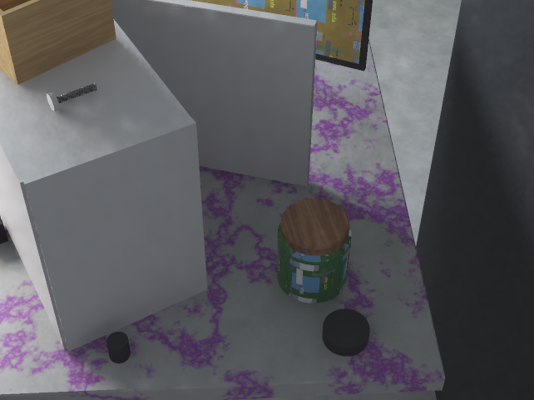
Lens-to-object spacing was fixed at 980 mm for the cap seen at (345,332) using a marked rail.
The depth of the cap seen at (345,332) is 980 mm.
